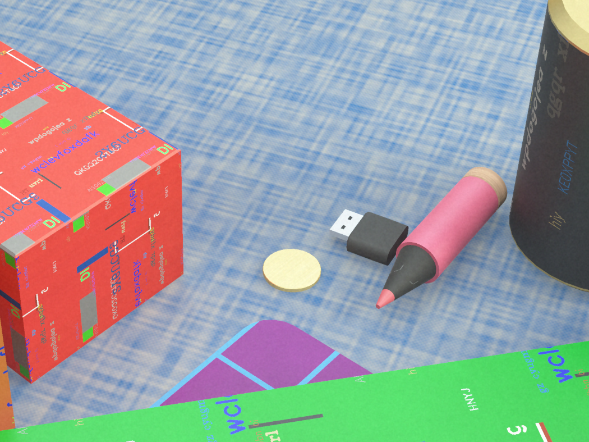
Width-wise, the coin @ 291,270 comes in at 0.022 m.
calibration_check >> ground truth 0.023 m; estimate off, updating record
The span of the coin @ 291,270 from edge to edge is 0.023 m.
